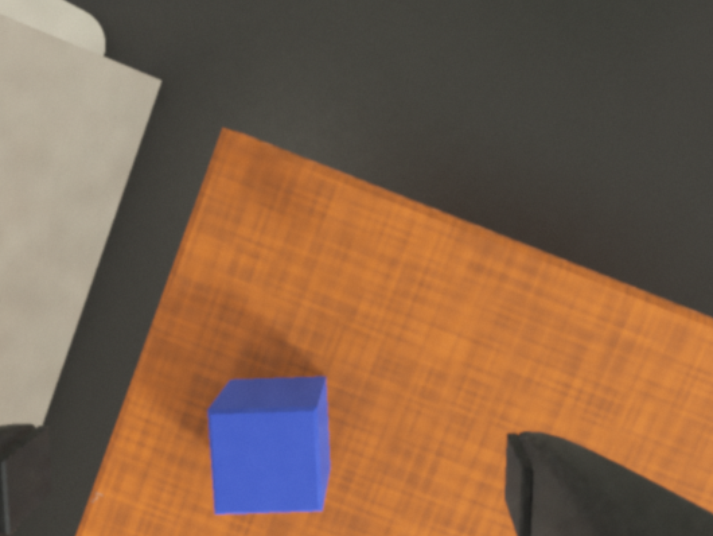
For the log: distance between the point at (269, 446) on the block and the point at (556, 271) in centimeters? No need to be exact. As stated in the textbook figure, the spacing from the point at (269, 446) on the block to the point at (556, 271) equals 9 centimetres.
9
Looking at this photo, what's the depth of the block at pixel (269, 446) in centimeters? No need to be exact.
17
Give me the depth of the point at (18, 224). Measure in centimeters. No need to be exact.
73
